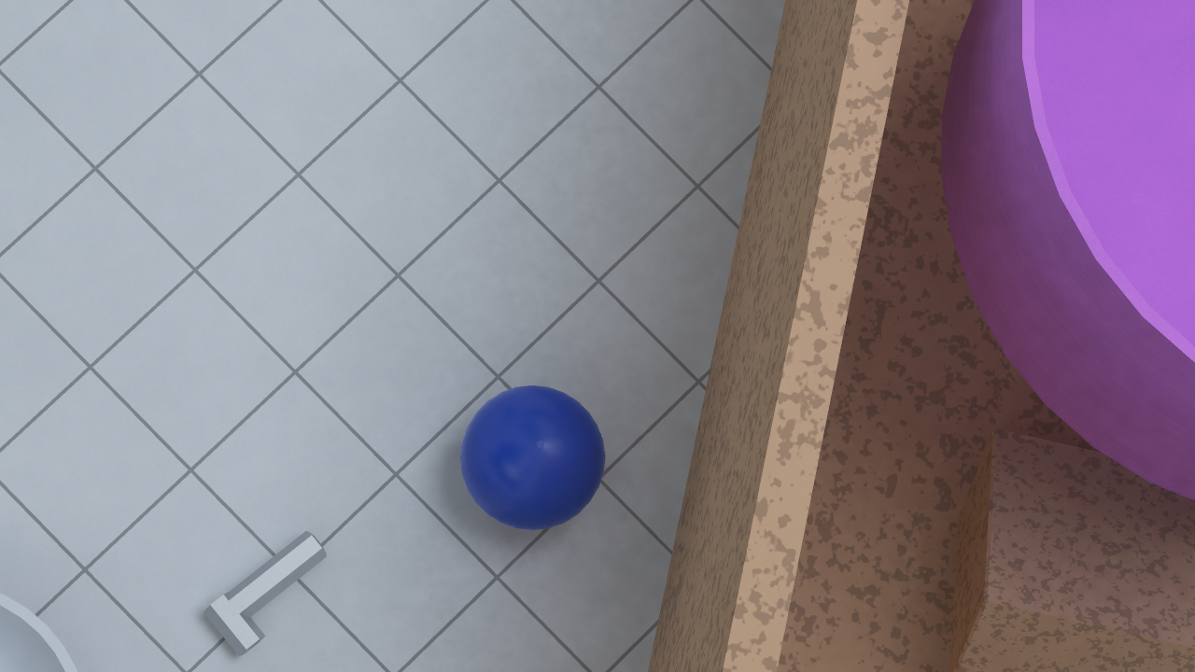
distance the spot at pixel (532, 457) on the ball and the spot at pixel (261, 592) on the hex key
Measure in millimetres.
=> About 85mm.
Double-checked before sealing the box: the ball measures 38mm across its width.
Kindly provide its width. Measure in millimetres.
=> From what you told me, 38mm.
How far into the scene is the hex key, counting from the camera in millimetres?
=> 1120mm.
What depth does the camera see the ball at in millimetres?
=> It's 1105mm away.
